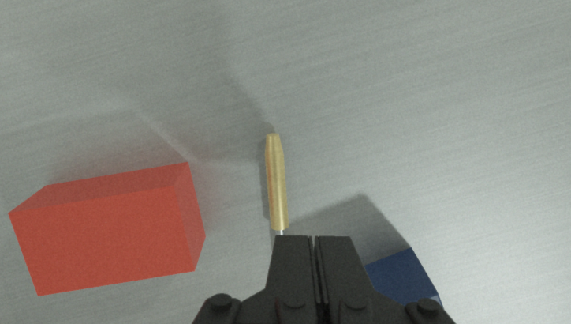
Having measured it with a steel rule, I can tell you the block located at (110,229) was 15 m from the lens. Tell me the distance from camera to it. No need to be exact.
15 m can't be right. It looks like about 15 cm.
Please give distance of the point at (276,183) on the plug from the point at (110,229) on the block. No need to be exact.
approx. 6 cm
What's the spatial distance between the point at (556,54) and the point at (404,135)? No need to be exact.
approx. 6 cm
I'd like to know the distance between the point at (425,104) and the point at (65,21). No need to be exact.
approx. 12 cm
